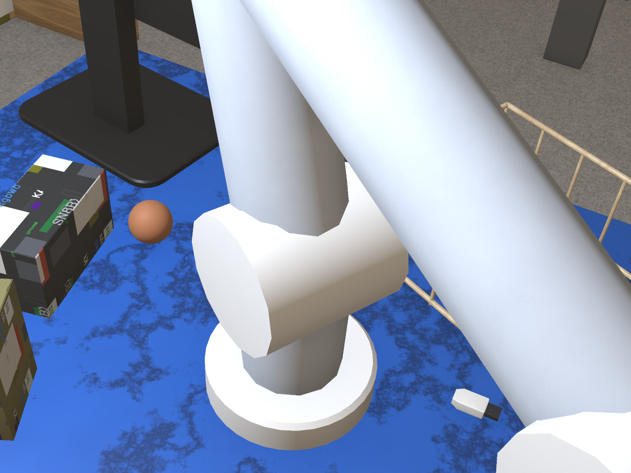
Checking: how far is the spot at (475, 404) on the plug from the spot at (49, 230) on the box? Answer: Approximately 0.386 meters.
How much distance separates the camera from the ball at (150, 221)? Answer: Approximately 0.763 meters.
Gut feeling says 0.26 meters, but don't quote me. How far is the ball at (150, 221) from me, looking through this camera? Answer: Approximately 0.763 meters.
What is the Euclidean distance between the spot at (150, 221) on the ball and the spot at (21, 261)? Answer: Approximately 0.133 meters.
